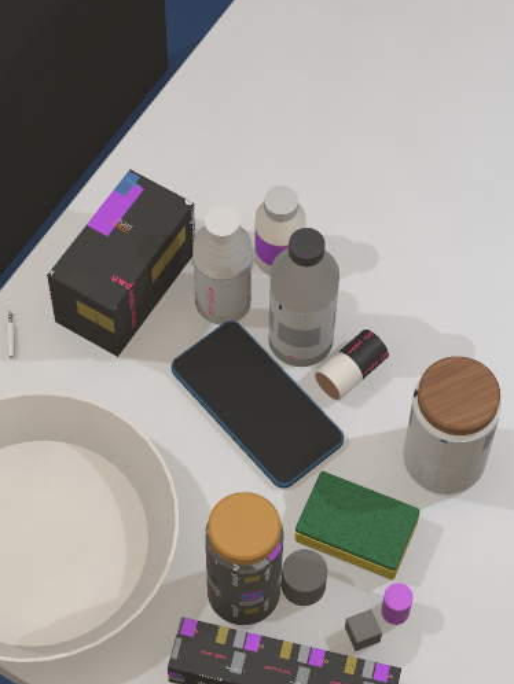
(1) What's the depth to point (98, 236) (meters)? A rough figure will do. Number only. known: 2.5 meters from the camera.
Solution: 2.5
